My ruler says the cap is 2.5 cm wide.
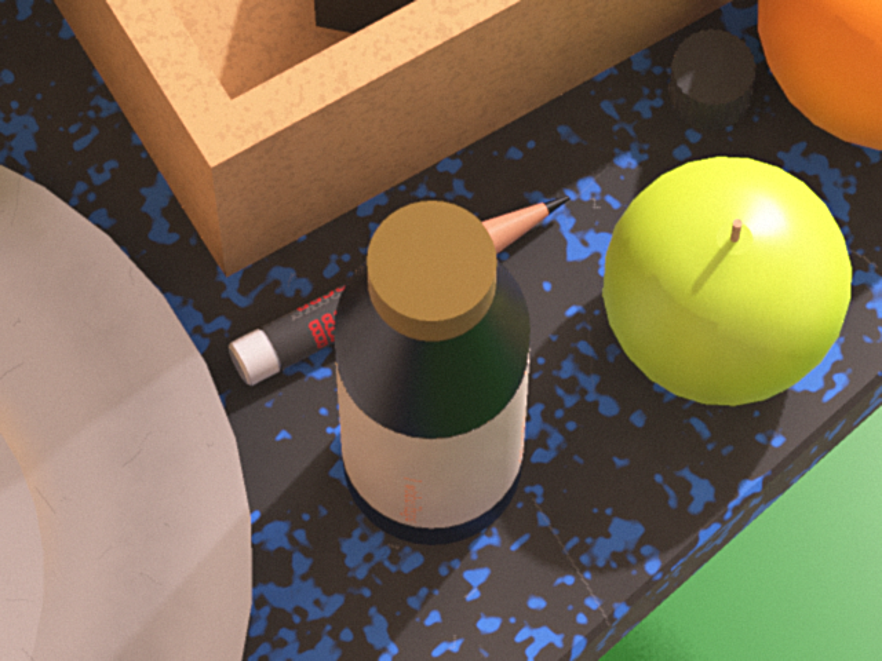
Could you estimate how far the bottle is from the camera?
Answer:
103.7 cm
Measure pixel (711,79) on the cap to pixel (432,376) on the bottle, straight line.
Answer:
19.6 cm
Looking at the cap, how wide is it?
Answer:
2.5 cm
